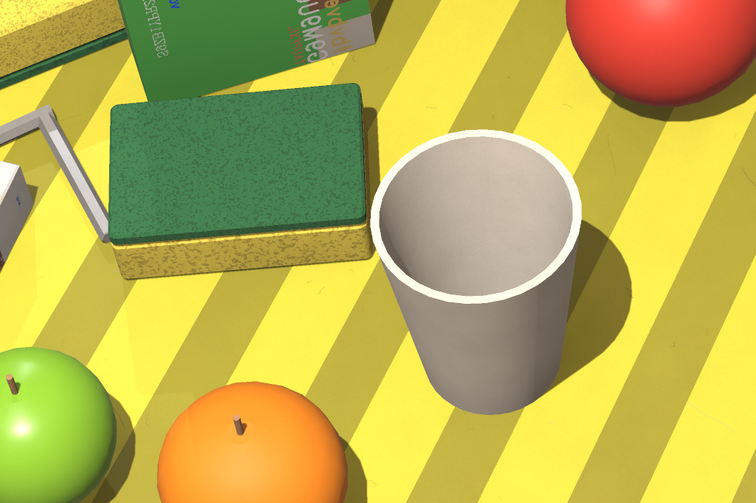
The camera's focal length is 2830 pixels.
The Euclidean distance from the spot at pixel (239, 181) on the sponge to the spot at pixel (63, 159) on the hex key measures 8.4 centimetres.
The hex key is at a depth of 111 centimetres.
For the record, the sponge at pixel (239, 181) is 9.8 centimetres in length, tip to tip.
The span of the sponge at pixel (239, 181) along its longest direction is 9.8 centimetres.
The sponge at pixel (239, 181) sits 106.1 centimetres from the camera.
